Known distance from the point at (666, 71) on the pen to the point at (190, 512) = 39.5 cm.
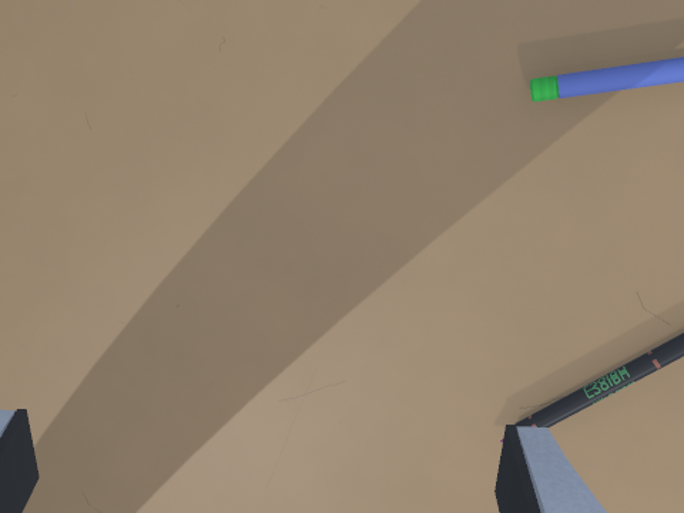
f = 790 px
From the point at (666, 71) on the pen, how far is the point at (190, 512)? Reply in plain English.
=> Straight-line distance, the point at (666, 71) on the pen to the point at (190, 512): 39.5 cm.
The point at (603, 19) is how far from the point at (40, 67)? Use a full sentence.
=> The Euclidean distance from the point at (40, 67) to the point at (603, 19) measures 32.3 cm.
